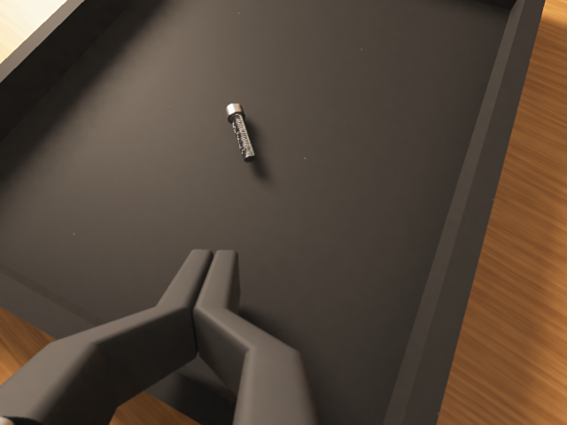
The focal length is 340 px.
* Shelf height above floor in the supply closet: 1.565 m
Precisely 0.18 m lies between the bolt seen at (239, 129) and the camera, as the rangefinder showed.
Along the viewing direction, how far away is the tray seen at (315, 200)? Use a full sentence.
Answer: The camera sees the tray seen at (315, 200) at a depth of 0.17 m.
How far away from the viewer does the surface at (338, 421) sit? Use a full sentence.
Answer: The range from the camera to the surface at (338, 421) is 0.132 m.
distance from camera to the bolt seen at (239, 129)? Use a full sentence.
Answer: The camera sees the bolt seen at (239, 129) at a depth of 0.18 m.
